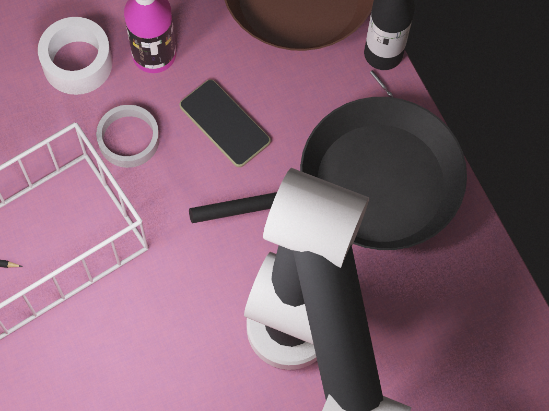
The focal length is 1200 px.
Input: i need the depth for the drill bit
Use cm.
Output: 182 cm
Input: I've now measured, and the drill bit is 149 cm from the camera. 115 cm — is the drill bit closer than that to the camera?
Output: no
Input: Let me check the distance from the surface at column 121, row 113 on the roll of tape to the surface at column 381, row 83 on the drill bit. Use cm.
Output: 32 cm
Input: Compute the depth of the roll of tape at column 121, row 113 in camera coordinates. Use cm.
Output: 147 cm
